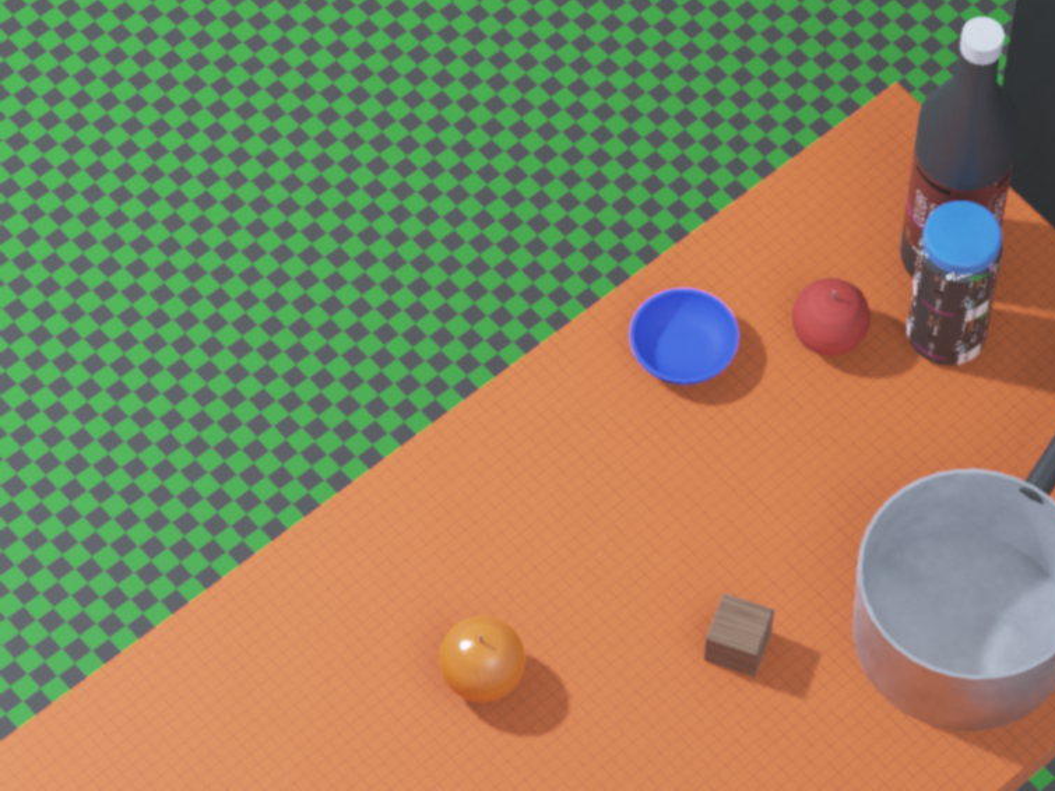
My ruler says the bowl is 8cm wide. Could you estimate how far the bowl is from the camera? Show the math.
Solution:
Actual size = 8.0 cm (from the question)
Edge pixels: (630, 336), (737, 336)
Size in pixels = 737 - 630 = 107 px
Focal length ≈ 3840 px
Depth = focal length · actual size / size in pixels = 3840 · 8.0 / 107 = 287.1 cm
